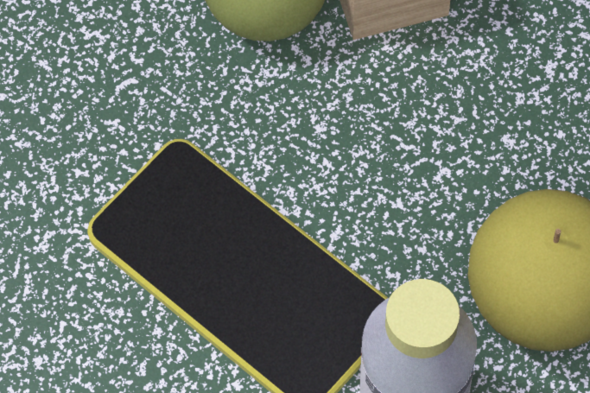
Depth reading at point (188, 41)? 114.3 cm
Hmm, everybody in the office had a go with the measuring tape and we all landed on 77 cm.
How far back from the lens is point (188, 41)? 77 cm
